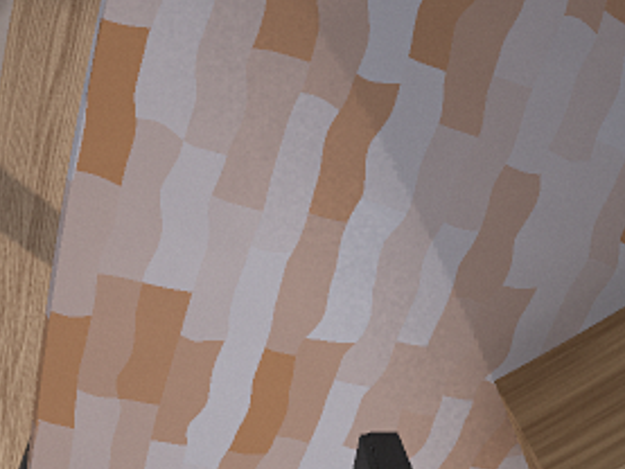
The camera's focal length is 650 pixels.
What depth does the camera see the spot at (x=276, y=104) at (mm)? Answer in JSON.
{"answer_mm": 184}
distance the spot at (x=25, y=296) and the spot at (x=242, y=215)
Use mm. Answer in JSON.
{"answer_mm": 1050}
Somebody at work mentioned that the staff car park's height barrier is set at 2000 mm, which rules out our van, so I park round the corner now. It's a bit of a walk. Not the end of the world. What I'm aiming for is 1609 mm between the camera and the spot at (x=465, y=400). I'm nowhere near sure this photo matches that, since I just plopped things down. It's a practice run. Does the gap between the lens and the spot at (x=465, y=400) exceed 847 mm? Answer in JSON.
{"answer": false}
